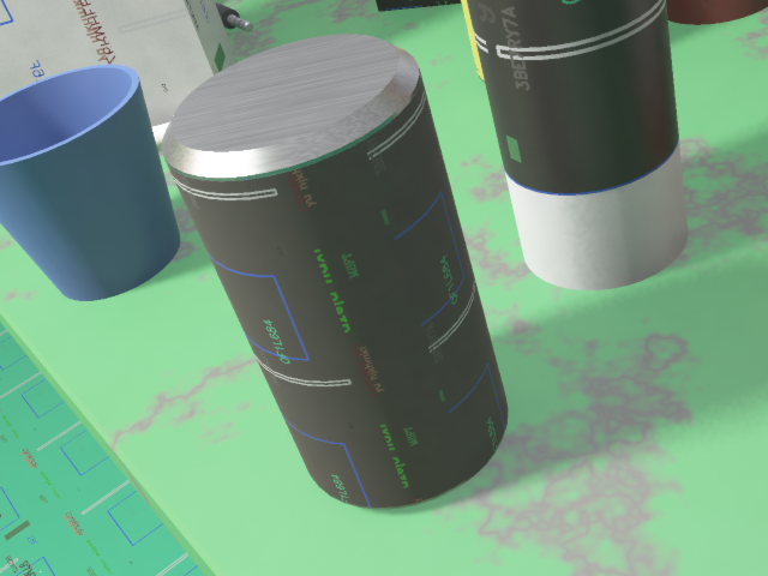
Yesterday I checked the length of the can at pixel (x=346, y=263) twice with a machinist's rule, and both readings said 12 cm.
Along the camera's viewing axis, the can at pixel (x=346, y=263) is 20.4 cm out.
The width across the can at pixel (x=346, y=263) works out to 5.8 cm.
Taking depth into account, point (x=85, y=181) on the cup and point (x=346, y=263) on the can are 17.3 cm apart.
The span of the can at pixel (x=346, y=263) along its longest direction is 12 cm.
